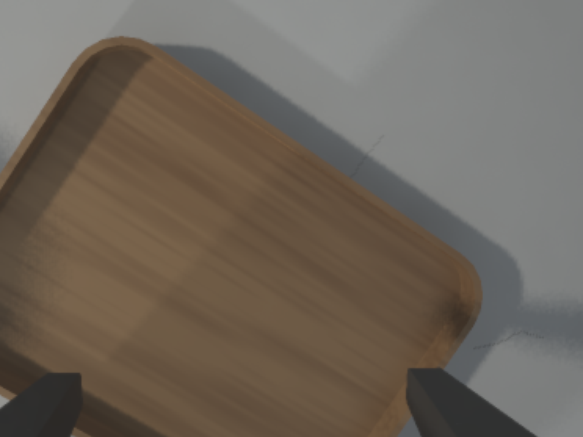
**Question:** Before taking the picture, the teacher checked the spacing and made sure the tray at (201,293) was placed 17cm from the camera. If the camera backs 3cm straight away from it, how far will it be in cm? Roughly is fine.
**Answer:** 20cm

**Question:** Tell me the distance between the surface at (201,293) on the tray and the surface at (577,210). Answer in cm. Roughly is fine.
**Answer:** 13cm

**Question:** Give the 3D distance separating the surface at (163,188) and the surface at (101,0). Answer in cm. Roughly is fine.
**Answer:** 6cm

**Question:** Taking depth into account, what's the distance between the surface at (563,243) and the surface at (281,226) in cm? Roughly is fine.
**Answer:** 10cm

